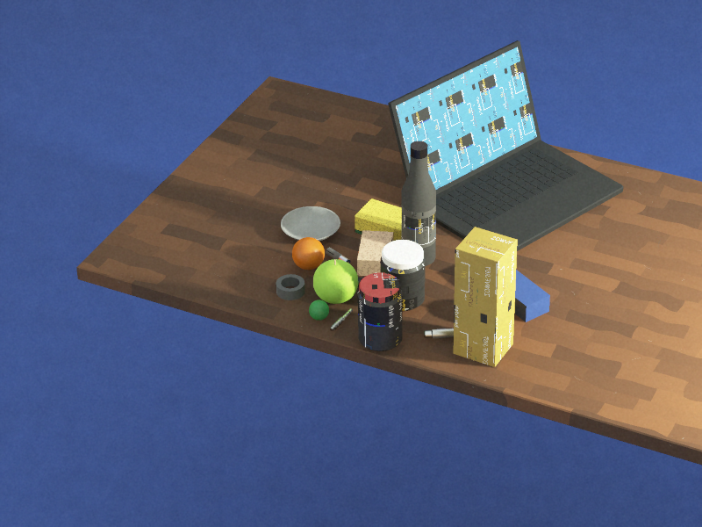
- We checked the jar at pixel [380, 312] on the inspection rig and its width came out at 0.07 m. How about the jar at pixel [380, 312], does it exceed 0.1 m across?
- no
